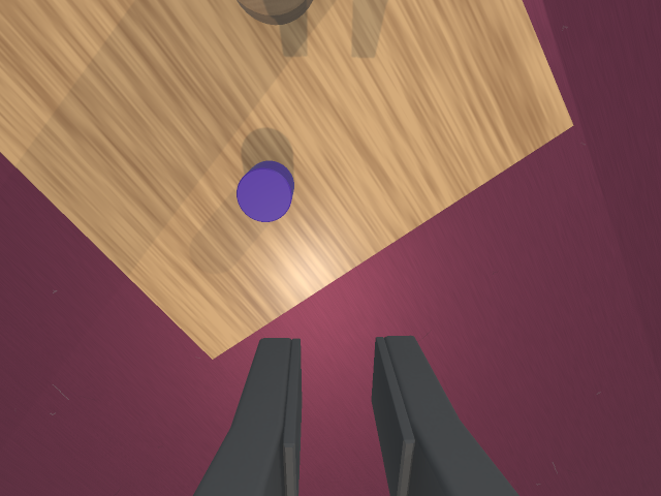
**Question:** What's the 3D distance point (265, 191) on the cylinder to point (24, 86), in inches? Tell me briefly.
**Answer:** Roughly 6.6 inches.

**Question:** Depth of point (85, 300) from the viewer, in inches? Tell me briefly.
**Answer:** The depth is 11.1 inches.

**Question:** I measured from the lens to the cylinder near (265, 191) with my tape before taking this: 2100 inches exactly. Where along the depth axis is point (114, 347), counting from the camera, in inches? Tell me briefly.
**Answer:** 11.8 inches or so.

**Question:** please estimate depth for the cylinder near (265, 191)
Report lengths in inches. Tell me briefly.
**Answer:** Roughly 8.8 inches. The 2100 inches figure must have the wrong number or unit.

